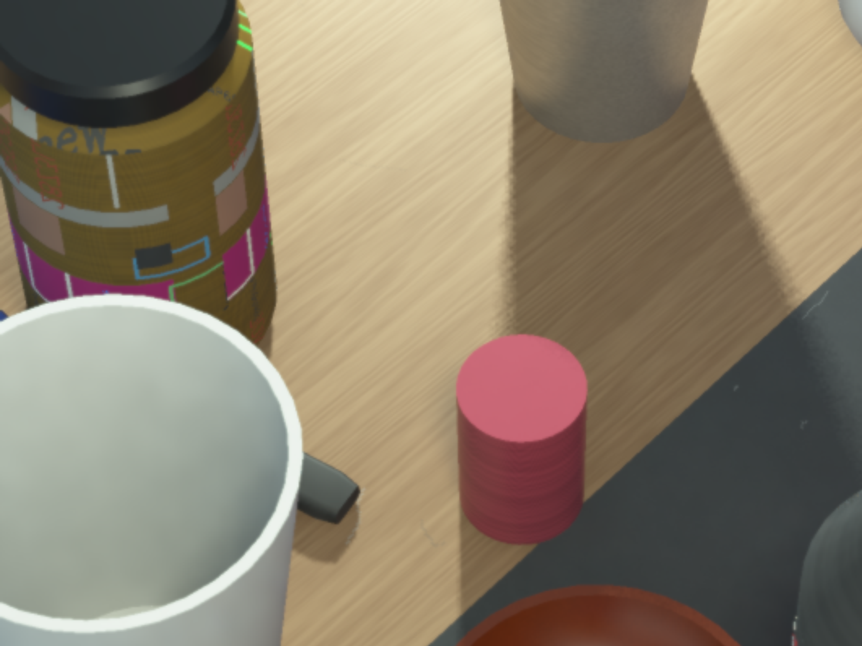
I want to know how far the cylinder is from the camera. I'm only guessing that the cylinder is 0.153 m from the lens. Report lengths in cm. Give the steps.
True span: about 3.2 cm
Endpoints: (458, 439), (585, 439)
Span in pixels = 585 - 458 = 127 px
Focal length: about 3390 px
Depth = focal length * true span / span in pixels = 3390 * 3.2 / 127 = 85.4 cm
